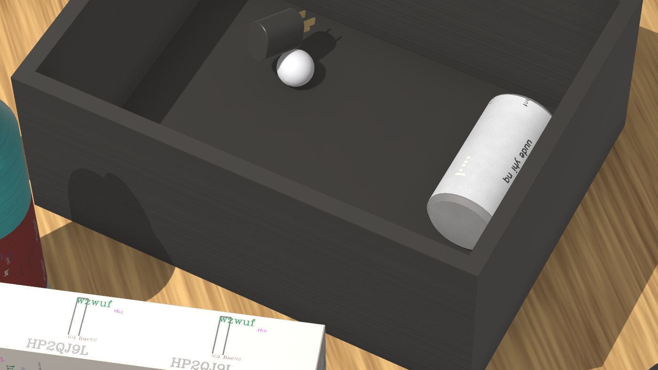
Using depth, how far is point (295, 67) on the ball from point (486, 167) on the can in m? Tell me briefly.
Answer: I'd say 0.21 metres.
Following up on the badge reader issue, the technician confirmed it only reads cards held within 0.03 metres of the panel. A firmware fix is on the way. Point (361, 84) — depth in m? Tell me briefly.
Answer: Its depth is about 2.08 metres.
